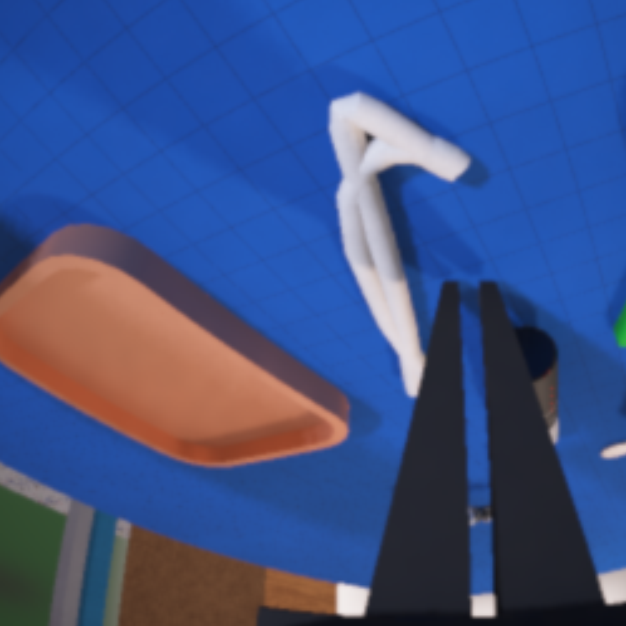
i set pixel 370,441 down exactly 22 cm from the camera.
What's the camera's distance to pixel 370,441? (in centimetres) 22
